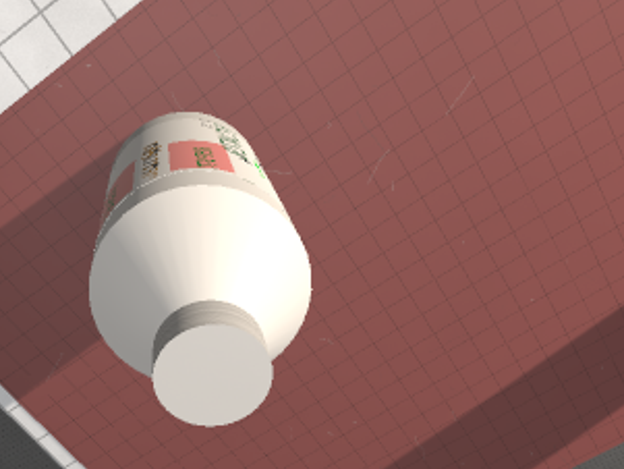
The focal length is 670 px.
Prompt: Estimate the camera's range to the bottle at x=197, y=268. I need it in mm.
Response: 178 mm

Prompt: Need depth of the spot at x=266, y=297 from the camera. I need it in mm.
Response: 186 mm

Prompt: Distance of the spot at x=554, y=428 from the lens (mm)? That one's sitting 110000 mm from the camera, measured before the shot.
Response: That 110000 mm doesn't fit this picture. I'd estimate 403 mm.

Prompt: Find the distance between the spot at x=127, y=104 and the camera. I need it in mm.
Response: 286 mm

